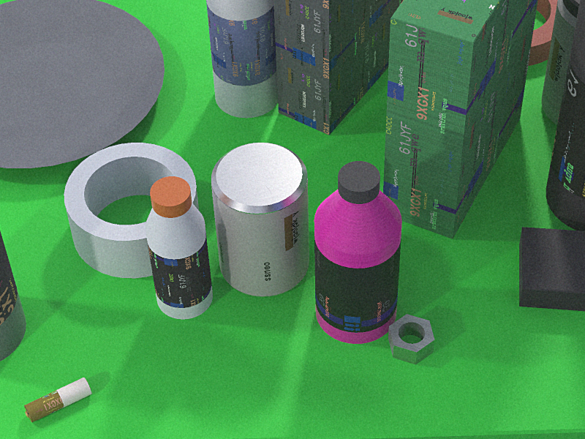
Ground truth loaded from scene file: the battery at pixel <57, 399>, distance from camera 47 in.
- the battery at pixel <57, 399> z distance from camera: 47 in
